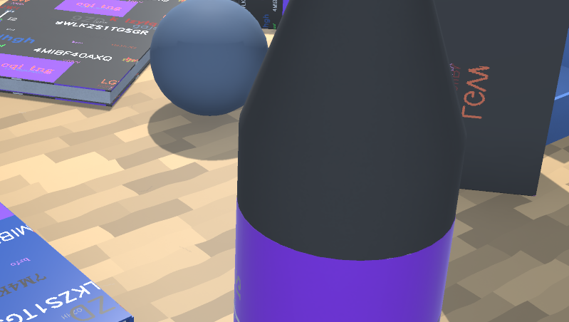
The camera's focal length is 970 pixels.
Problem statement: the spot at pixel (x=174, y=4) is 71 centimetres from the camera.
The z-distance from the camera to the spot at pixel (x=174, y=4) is 71 centimetres.
